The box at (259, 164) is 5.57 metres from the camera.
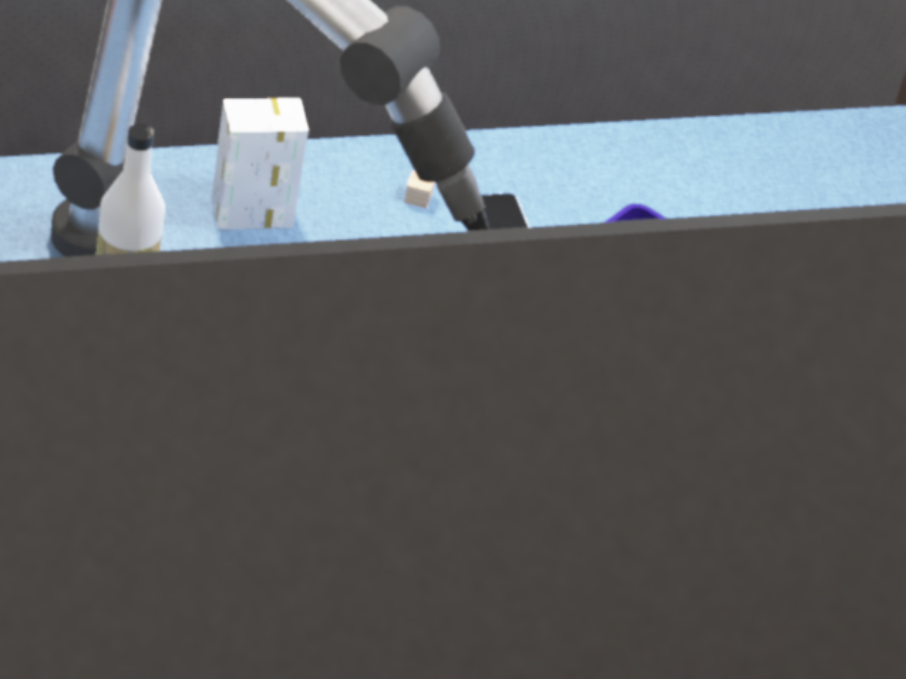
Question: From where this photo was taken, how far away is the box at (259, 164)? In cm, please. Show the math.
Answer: Depth = 557.0 cm (given)
No estimate is needed, so the answer is 557.0 cm.
